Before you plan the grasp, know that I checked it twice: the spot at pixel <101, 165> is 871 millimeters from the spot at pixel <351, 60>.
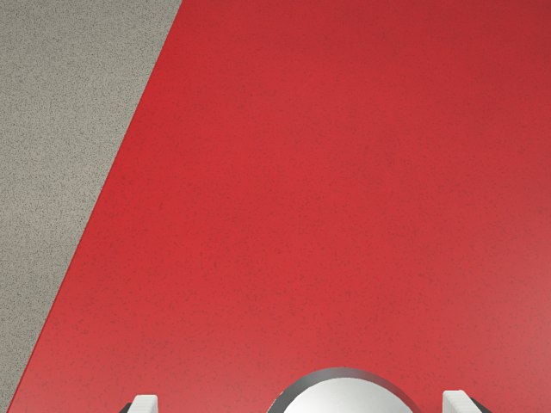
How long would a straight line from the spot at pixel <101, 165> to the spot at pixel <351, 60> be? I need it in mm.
871 millimeters
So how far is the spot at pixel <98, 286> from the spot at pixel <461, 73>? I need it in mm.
309 millimeters
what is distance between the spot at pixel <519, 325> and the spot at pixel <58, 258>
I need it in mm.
916 millimeters
